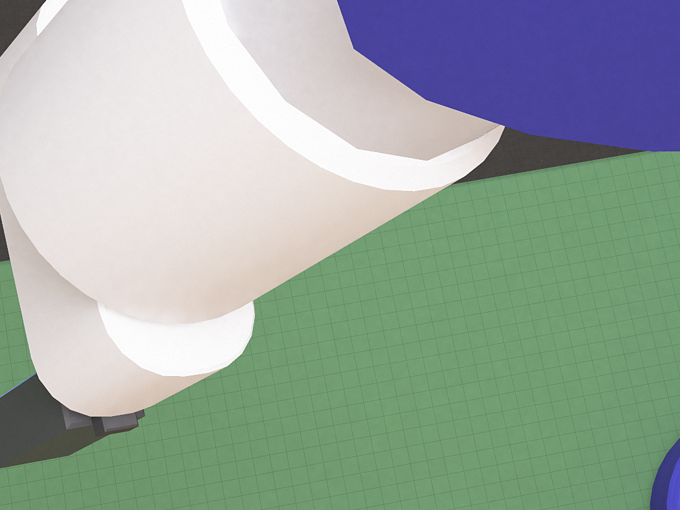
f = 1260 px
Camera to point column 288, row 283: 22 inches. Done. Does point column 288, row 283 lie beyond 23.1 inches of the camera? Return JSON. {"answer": false}
